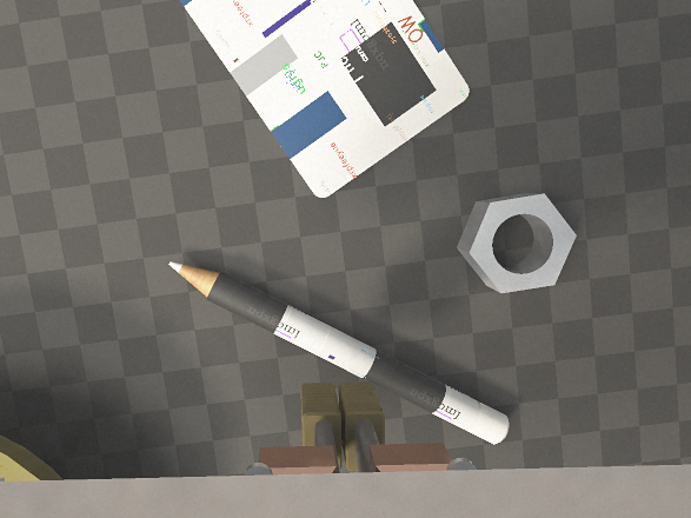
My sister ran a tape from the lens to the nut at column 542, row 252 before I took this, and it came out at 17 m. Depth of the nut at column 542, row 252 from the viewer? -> Roughly 17 centimetres. The 17 m figure must have the wrong number or unit.
